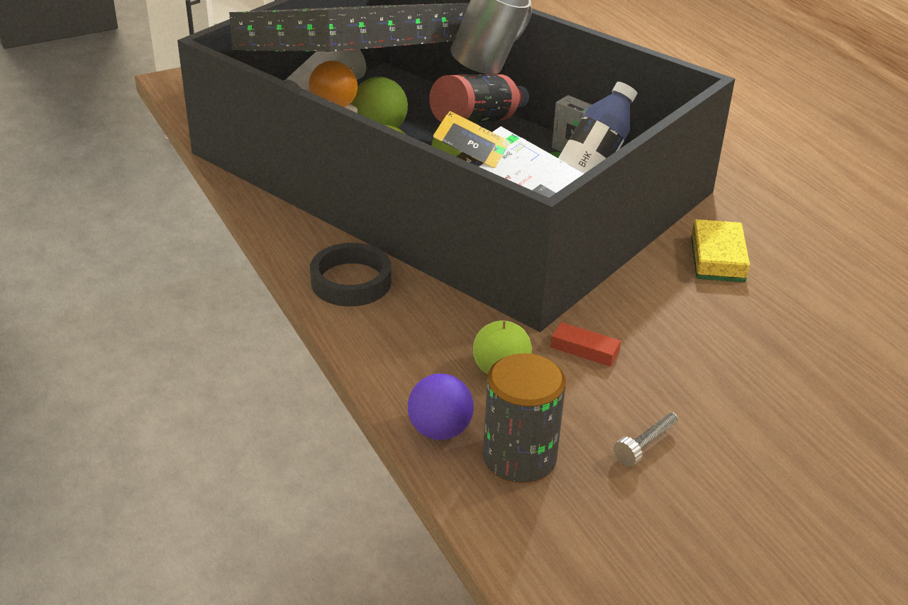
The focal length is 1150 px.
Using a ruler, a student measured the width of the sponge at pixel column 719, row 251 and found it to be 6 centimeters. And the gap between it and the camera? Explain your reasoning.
Real size: about 6.0 cm (given)
Endpoints: (692, 248), (746, 252)
Size in the image = sqrt((746 - 692)^2 + (252 - 248)^2) = 54 px
Depth = focal length * real size / size in the image = 1150 * 6.0 / 54 = 127.8 cm
